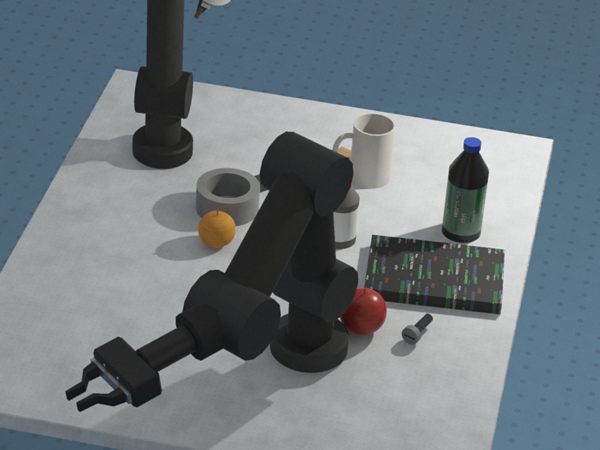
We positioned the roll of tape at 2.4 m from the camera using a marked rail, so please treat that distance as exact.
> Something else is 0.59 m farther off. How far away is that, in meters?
2.99 m
